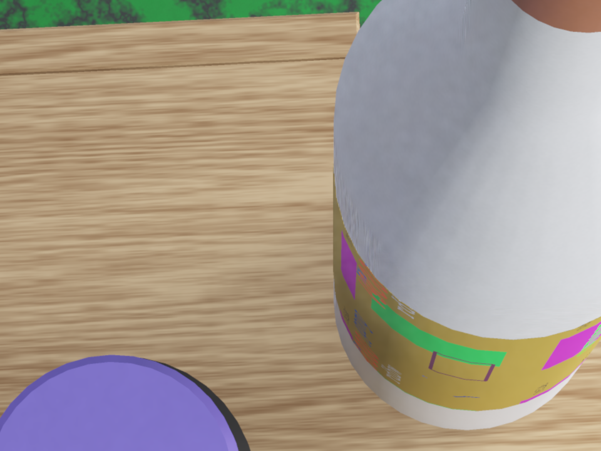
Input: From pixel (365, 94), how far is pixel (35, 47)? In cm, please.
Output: 23.5
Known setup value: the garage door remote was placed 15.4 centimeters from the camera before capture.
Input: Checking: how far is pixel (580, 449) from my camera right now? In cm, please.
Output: 56.6
